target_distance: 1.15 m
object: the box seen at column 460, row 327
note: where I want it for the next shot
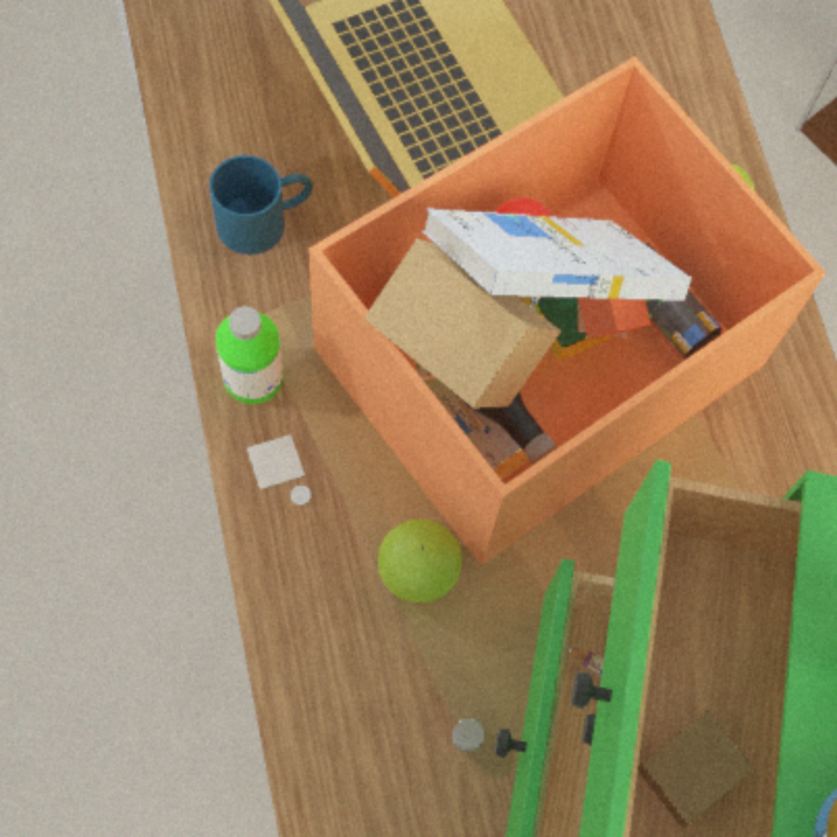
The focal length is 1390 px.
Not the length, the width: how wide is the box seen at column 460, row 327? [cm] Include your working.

Distance from the camera ≈ 124.4 cm
Edges: (428, 370), (484, 291)
Span in the image = √((484 - 428)² + (370 - 291)²) = 97 px
Real span = distance from the camera · span in the image / focal length = 124.4 · 97 / 1390 = 8.7 cm
